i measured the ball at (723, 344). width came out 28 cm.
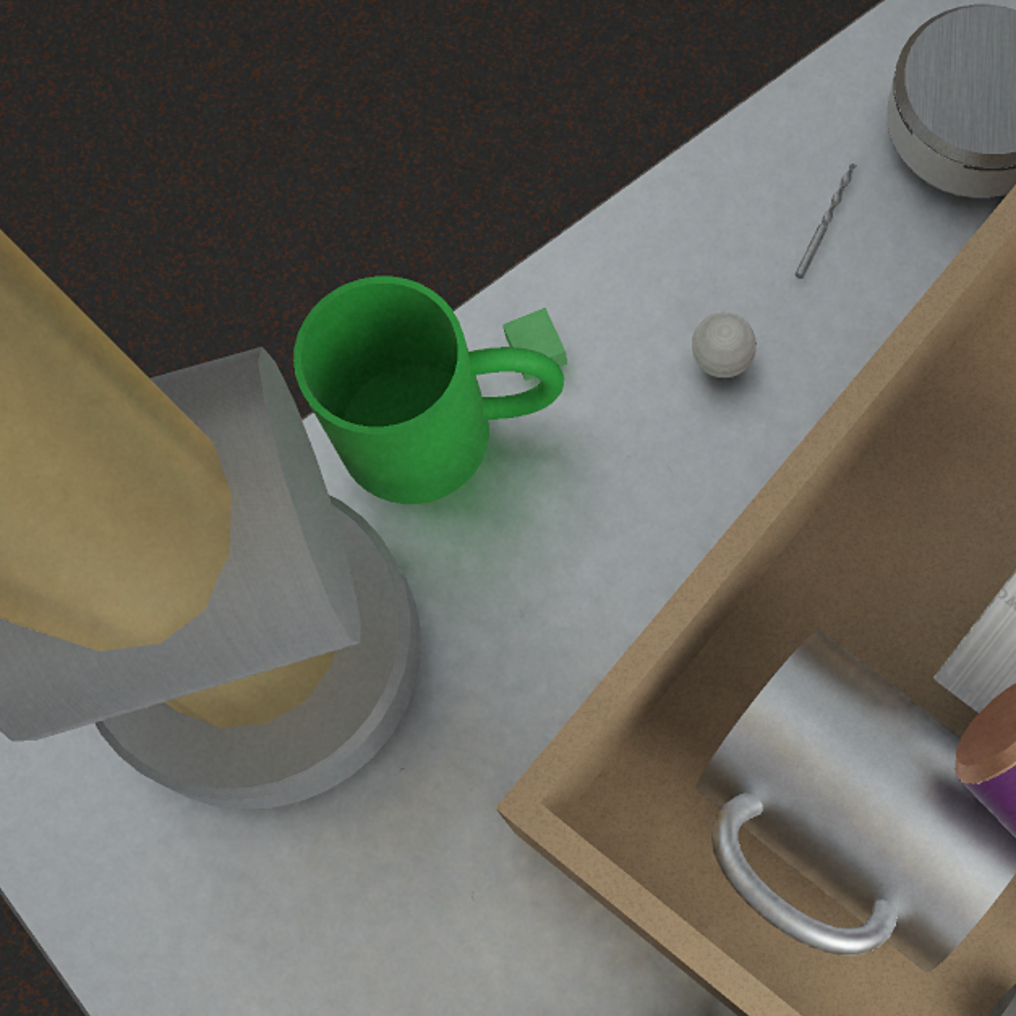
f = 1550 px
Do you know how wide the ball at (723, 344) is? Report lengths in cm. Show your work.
28 cm can't be right, so I'll go by the picture.
Distance ≈ 67.8 cm
Edge pixels: (692, 345), (755, 345)
Size in the image = 755 − 692 = 63 px
Actual size = distance × size in the image / focal length = 67.8 × 63 / 1550 = 2.8 cm
